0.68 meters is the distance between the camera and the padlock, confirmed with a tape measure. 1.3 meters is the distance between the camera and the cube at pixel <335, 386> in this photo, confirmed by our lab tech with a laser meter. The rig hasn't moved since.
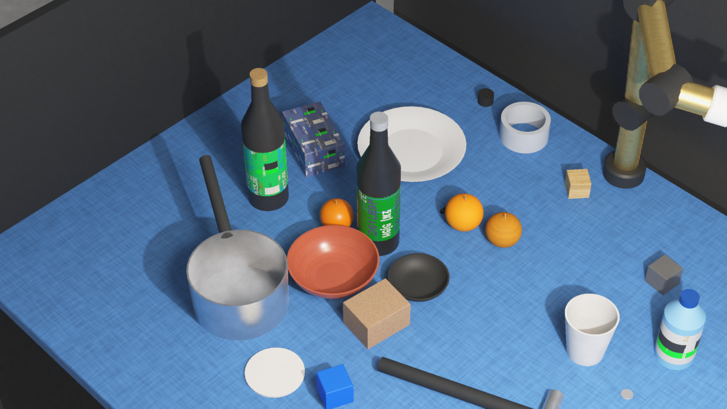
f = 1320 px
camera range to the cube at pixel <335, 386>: 1.3 meters
